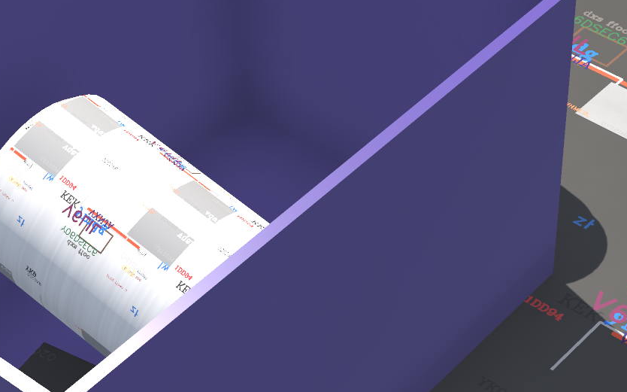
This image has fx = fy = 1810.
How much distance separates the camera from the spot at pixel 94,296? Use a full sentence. The distance between the lens and the spot at pixel 94,296 is 29 inches.
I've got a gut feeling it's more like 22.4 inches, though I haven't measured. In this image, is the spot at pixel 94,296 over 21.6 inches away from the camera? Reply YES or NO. YES.
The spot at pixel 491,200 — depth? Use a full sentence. The range from the camera to the spot at pixel 491,200 is 30.8 inches.
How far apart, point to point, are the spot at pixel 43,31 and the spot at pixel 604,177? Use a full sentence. The spot at pixel 43,31 and the spot at pixel 604,177 are 11.7 inches apart.
